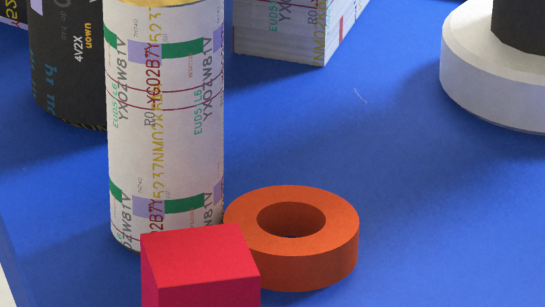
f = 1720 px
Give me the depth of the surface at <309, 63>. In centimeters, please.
97.3 cm

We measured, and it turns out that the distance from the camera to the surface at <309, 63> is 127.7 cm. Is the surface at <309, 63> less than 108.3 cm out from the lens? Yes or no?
no

